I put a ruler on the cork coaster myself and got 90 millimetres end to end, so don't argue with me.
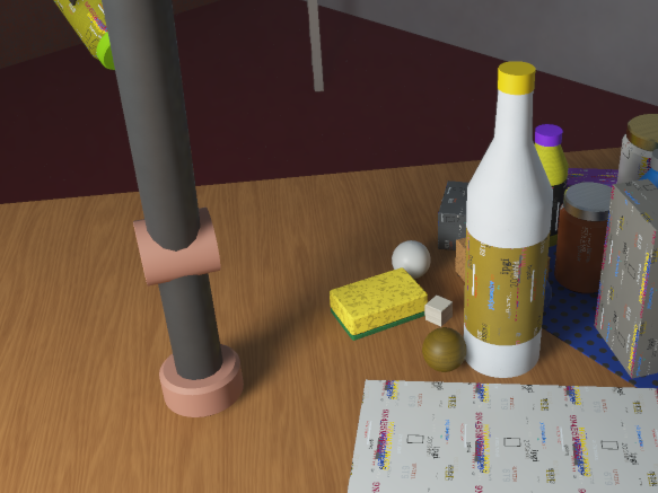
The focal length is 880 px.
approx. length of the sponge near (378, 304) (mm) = 93
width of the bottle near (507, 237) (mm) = 73
